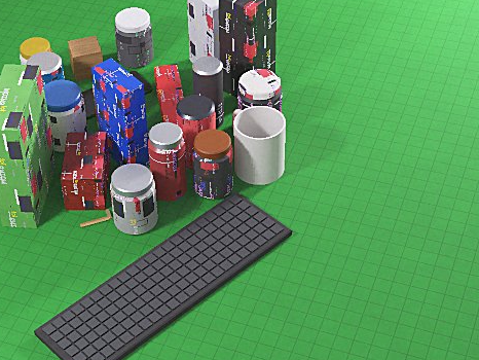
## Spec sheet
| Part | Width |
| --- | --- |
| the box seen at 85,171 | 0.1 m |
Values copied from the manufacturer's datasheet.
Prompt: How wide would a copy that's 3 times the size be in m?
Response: 0.3 m

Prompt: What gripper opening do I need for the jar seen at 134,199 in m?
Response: 0.09 m

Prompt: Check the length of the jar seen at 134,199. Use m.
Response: 0.15 m

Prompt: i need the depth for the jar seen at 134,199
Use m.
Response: 2.27 m

